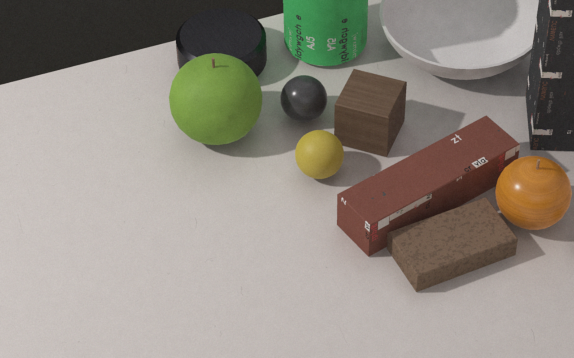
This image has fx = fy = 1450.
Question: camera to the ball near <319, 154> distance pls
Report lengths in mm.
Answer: The depth is 1241 mm.

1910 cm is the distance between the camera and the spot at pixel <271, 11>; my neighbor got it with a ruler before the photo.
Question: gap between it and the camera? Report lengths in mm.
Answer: It looks closer to 1910 mm, so I'd double-check that 1910 cm.

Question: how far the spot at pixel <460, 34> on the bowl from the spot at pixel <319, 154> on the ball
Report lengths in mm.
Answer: It comes to 241 mm.

